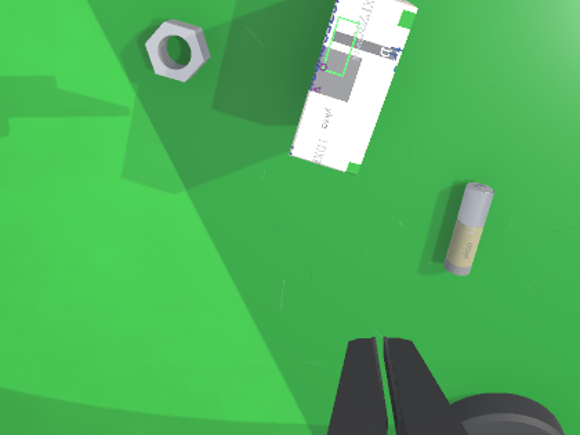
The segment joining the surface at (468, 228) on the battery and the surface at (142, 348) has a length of 21.9 cm.
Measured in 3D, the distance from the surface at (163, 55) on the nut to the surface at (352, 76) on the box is 11.4 cm.
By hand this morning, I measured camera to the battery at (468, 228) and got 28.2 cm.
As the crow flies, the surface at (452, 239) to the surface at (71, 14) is 23.1 cm.
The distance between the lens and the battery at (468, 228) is 28.2 cm.
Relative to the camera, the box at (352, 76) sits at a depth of 19.7 cm.
